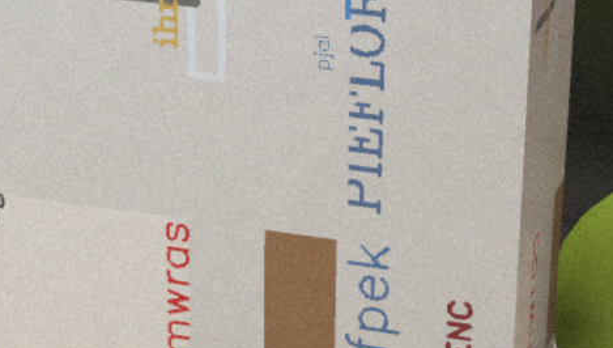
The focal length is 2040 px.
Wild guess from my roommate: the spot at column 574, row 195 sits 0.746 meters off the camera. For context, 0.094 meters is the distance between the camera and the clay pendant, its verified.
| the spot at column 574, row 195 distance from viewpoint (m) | 0.664 |
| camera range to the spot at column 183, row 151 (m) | 0.5 |
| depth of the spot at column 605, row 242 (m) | 0.539 |
